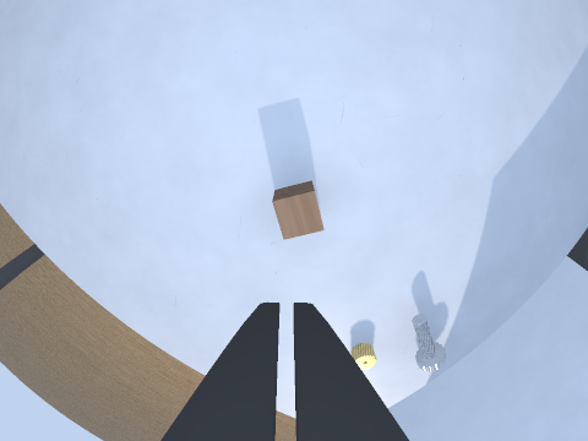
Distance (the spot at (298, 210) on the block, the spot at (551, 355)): 52.4 cm.
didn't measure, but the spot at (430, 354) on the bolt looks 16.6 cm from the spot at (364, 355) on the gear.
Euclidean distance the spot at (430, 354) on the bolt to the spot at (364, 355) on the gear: 8.4 cm.
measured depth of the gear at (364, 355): 28.6 cm.
